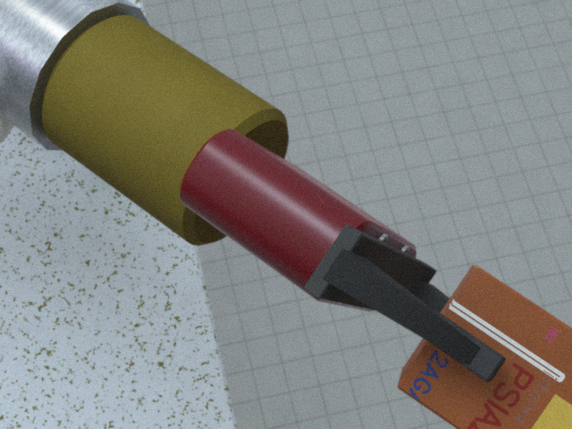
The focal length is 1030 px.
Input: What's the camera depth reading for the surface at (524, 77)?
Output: 1.725 m
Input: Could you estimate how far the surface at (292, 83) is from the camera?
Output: 1.704 m
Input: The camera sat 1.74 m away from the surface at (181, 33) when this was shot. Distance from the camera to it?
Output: 1.74 m
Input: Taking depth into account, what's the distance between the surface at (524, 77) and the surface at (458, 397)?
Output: 1.489 m
